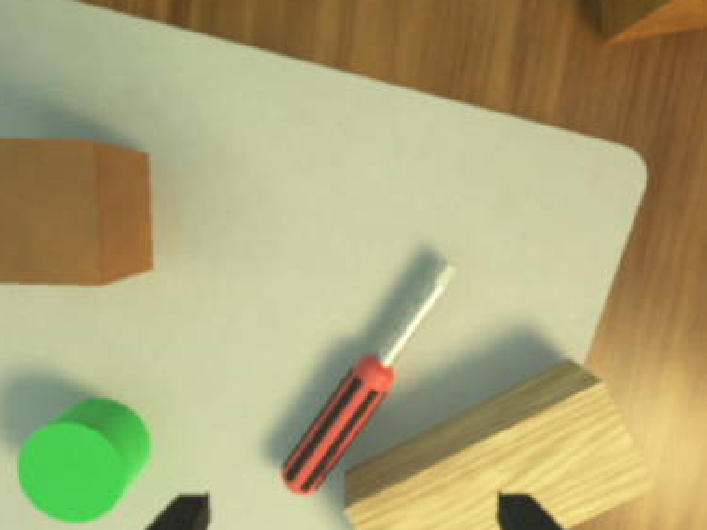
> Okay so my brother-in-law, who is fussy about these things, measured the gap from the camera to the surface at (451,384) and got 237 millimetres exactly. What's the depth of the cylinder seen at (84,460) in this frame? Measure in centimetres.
21.1 cm
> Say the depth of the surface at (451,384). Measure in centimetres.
23.7 cm
